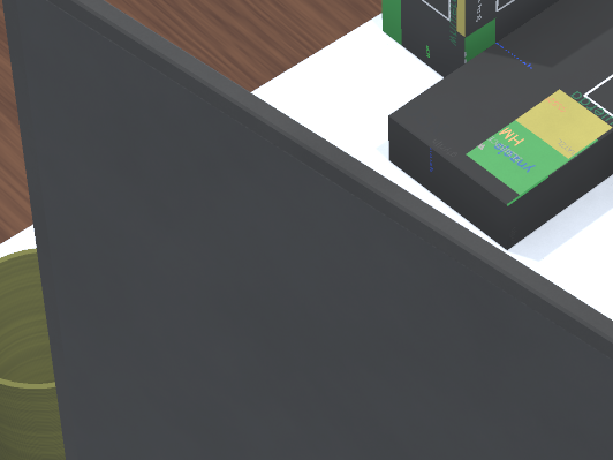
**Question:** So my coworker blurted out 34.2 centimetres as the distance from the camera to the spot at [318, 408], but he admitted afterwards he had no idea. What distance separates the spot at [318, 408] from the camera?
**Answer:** Roughly 126.7 centimetres.

